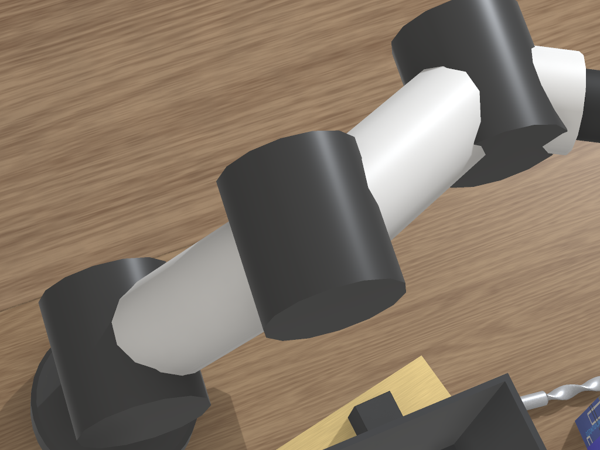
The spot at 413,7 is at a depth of 2.6 m.
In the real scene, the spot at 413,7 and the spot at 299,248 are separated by 1.5 m, point to point.
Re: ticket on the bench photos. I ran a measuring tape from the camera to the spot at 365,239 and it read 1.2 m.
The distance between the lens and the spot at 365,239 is 1.2 m.
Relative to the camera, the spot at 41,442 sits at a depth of 1.4 m.
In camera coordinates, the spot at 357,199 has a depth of 1.2 m.
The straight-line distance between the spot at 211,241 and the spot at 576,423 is 0.4 m.
